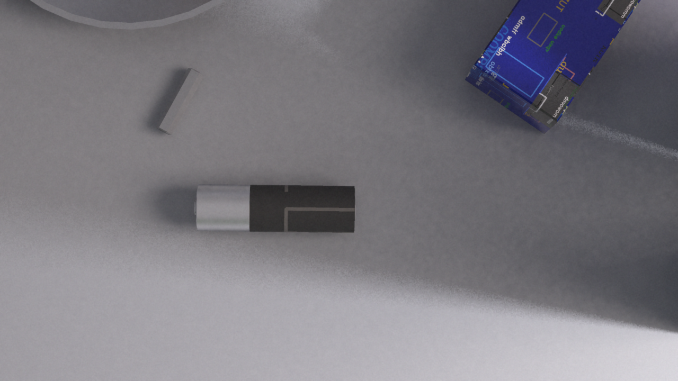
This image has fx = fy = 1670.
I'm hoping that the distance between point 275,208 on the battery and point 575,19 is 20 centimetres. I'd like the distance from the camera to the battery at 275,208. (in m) 0.733 m.
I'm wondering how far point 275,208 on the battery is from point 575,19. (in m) 0.155 m.
